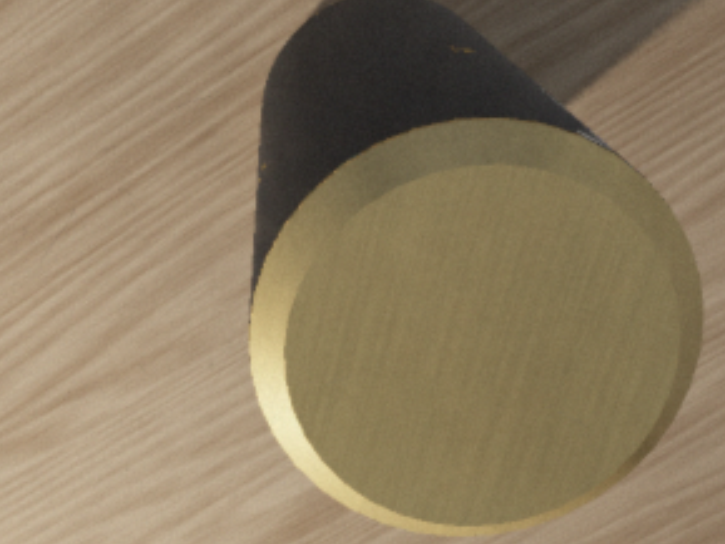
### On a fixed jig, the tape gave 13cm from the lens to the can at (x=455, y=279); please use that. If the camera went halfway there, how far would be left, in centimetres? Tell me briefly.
That would be 6.5cm.

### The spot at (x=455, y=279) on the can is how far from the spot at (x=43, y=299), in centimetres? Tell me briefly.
It comes to 16.6cm.

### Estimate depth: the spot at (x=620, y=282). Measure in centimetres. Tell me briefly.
That's 13.2cm.

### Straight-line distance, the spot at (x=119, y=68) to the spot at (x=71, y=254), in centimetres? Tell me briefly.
Straight line: 4.6cm.

